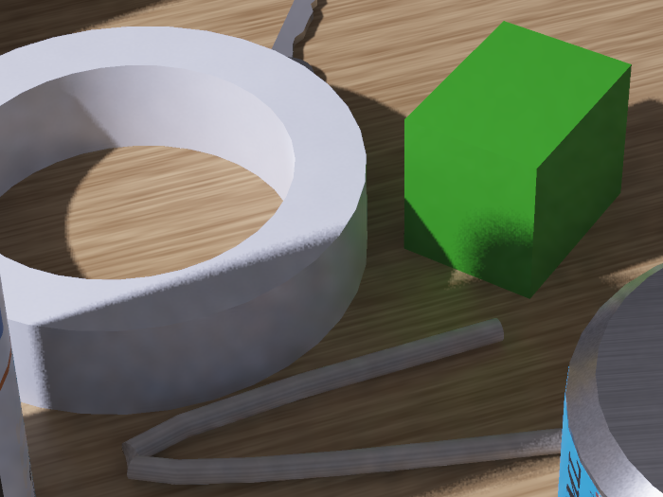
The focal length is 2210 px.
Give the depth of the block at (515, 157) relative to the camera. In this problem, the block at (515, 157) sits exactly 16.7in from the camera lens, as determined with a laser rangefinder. 16.7in.
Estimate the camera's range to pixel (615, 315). It's 11.5in away.
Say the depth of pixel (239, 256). It's 16.6in away.
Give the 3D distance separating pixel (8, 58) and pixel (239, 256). I get 3.3in.
